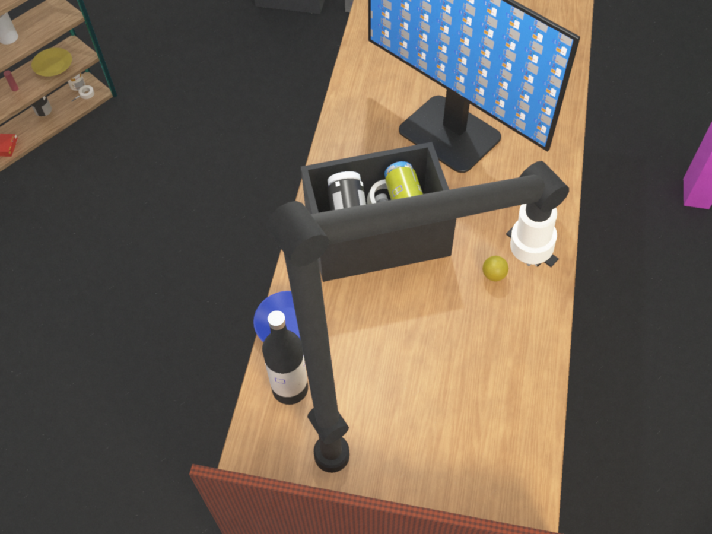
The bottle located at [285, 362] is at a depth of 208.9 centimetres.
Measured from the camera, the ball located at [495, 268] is 244.3 centimetres away.
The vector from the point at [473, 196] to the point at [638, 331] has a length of 241.9 centimetres.
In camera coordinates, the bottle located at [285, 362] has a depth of 208.9 centimetres.
